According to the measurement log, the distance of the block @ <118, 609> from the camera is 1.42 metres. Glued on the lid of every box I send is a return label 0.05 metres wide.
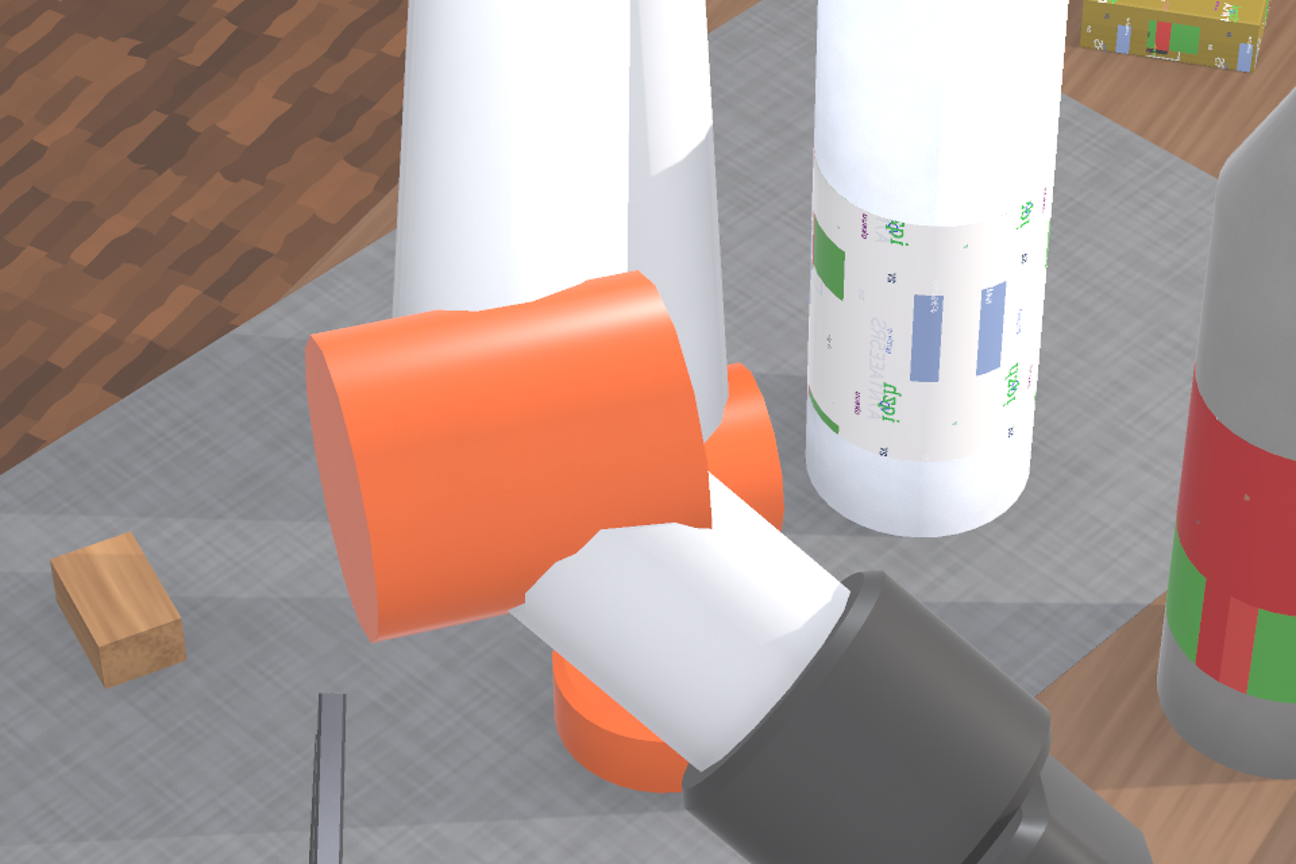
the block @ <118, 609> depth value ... 1.42 metres.
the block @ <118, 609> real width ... 0.04 metres.
